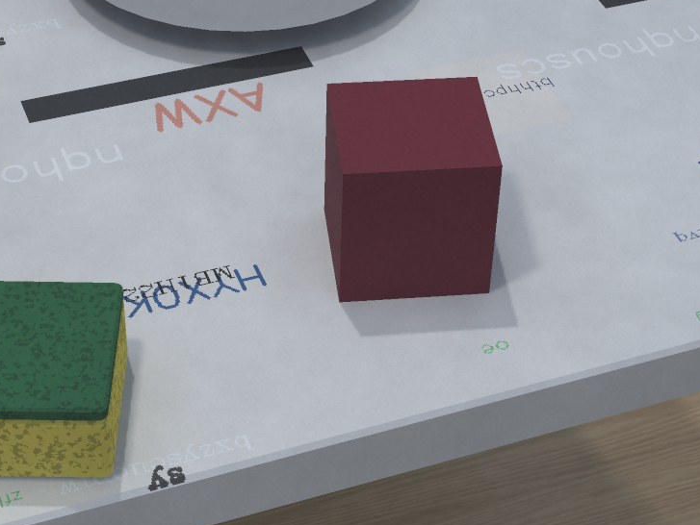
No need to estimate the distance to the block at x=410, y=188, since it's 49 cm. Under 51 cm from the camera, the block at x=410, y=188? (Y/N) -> Y
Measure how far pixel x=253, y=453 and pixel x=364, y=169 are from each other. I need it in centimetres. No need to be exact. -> 8 cm
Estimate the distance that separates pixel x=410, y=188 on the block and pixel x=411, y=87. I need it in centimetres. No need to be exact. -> 4 cm
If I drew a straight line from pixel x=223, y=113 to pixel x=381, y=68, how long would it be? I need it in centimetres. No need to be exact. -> 6 cm
